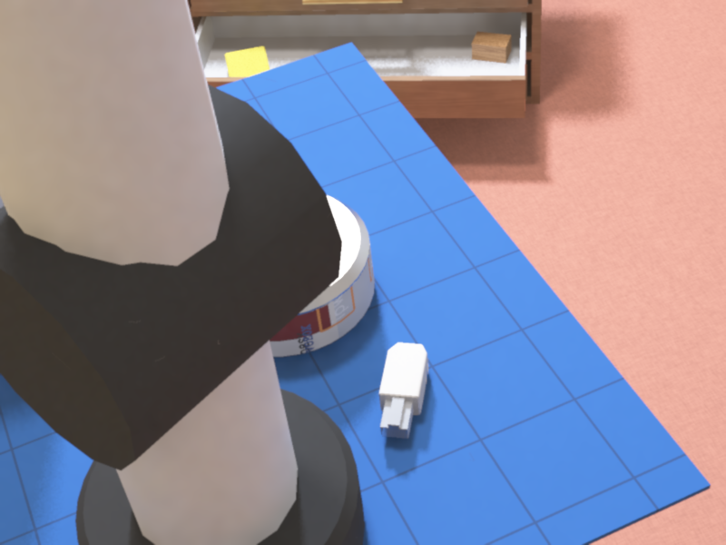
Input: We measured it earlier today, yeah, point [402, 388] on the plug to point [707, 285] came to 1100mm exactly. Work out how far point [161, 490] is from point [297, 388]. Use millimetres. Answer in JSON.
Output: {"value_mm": 111}
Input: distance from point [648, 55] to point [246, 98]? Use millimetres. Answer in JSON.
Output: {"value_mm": 1325}
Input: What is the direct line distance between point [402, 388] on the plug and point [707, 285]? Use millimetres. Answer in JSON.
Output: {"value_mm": 1100}
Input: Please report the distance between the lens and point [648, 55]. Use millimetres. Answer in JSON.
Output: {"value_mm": 1775}
